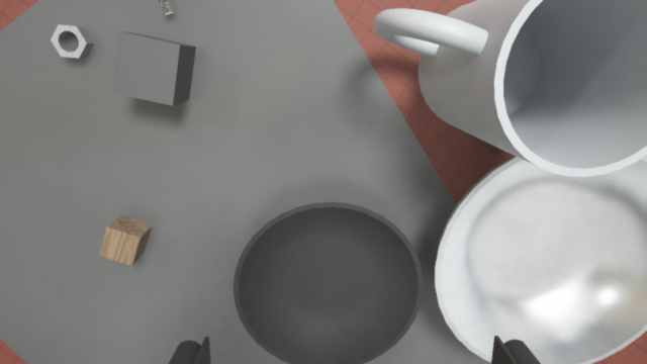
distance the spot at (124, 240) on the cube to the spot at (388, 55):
18.4 centimeters.
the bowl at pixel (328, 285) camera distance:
27 centimeters.
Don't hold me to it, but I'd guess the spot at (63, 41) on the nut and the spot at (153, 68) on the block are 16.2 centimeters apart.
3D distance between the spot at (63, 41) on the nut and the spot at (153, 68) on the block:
6.3 centimeters.
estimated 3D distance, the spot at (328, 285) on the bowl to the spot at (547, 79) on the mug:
17.7 centimeters.
